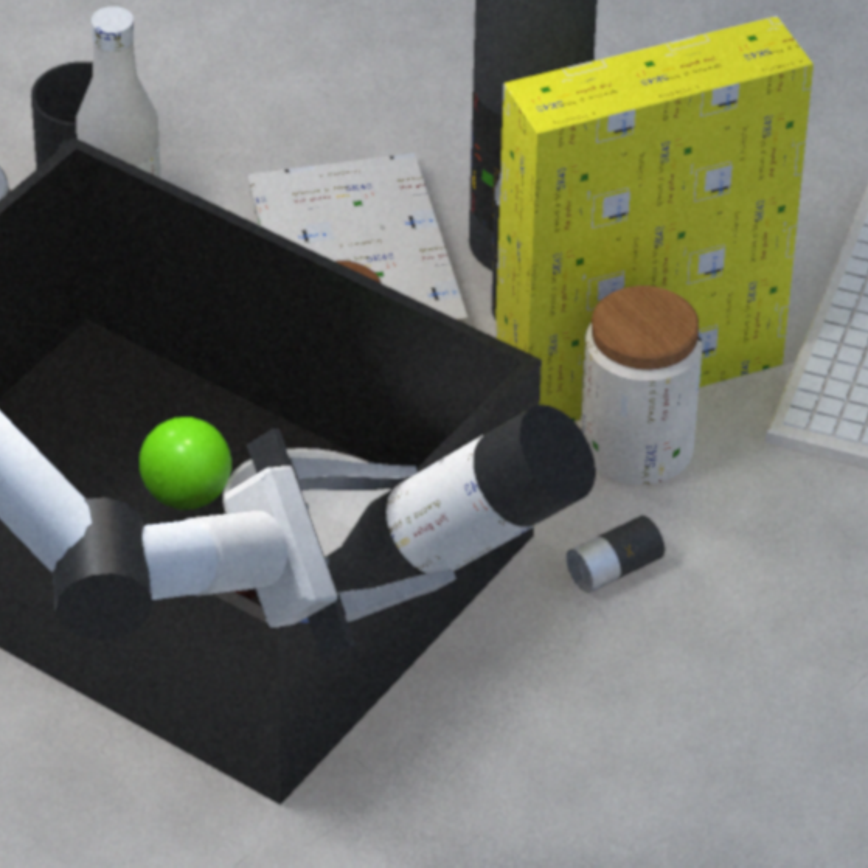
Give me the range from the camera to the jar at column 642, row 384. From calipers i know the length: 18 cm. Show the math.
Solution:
Actual size ≈ 18.0 cm (from the question)
Opposite edges: (635, 484), (647, 287)
Size in the image = √((647 - 635)² + (484 - 287)²) = 197 px
Focal length ≈ 3860 px
Depth = focal length · actual size / size in the image = 3860 · 18.0 / 197 = 352.7 cm
